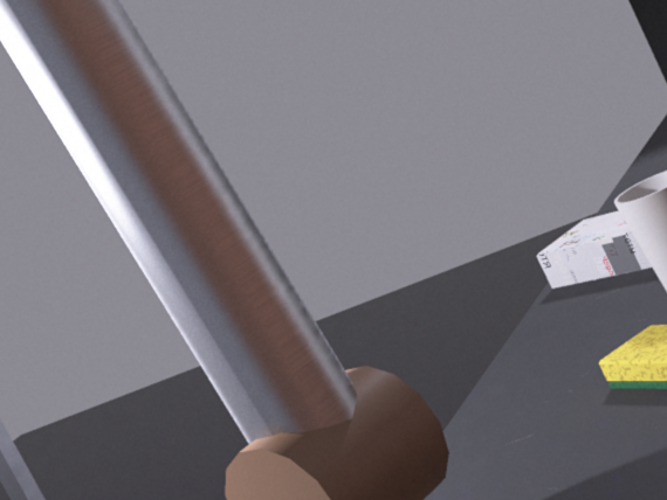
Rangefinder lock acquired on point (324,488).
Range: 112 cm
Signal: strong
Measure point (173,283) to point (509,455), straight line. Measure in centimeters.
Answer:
39.6 cm.
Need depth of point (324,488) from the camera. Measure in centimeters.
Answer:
112 cm.
